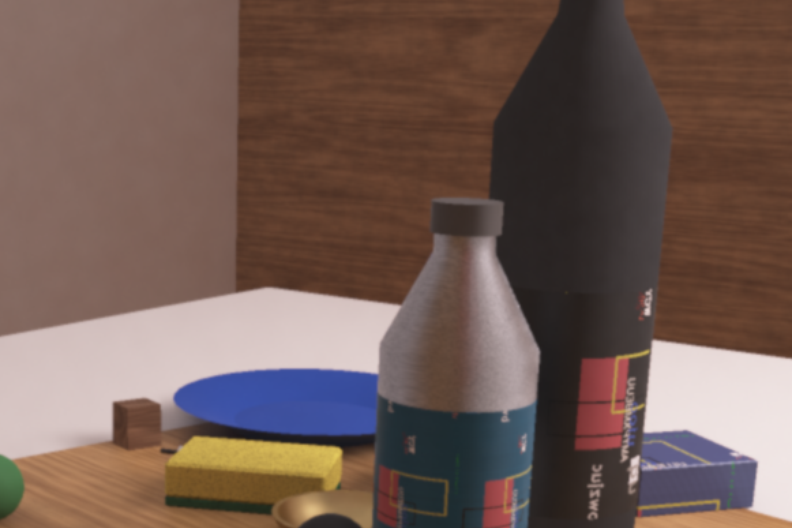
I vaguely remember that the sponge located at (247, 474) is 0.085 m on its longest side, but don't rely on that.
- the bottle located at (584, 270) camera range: 0.655 m
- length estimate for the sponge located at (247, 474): 0.106 m
